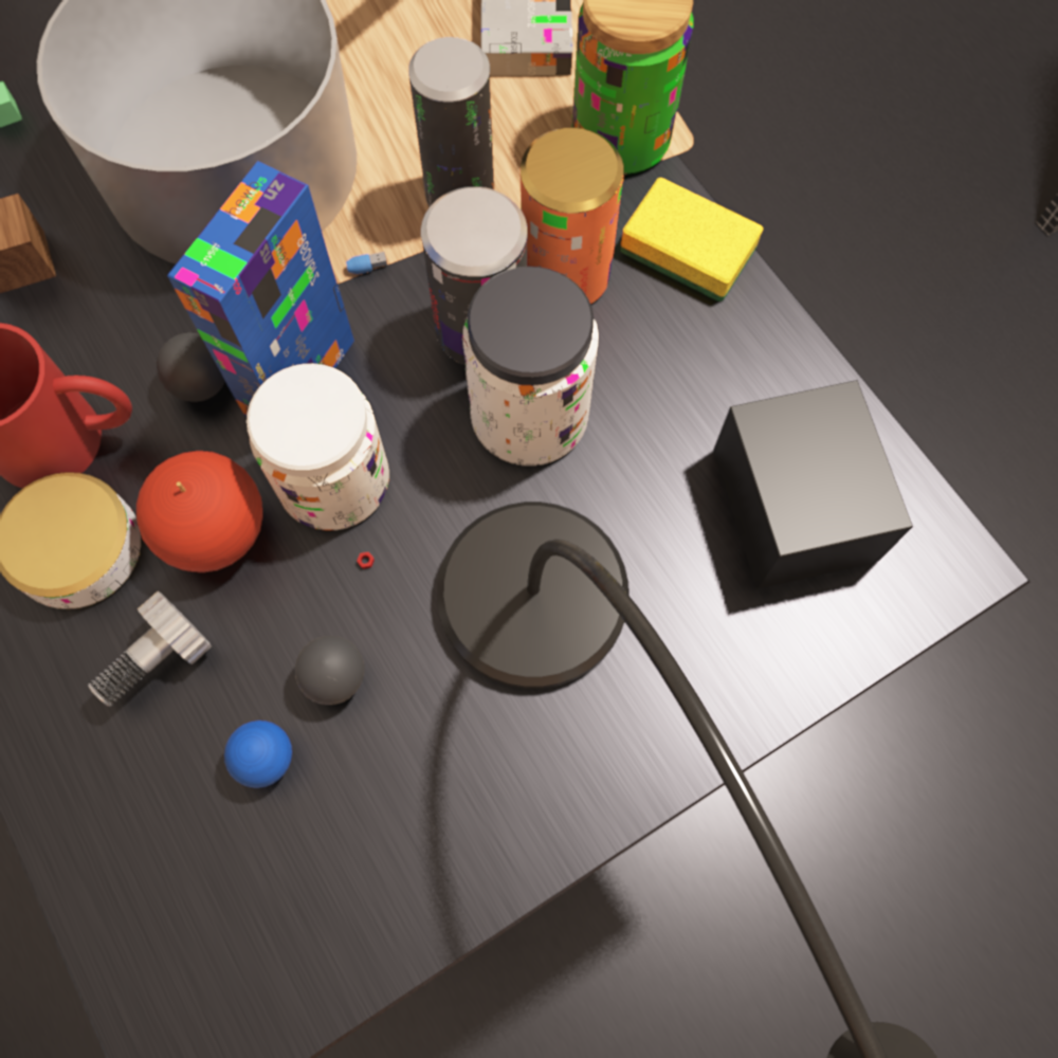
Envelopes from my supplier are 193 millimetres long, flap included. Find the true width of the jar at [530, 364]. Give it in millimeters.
~77 millimetres
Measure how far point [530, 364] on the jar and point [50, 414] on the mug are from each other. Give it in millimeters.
~308 millimetres
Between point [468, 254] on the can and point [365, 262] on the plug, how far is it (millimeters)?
~155 millimetres
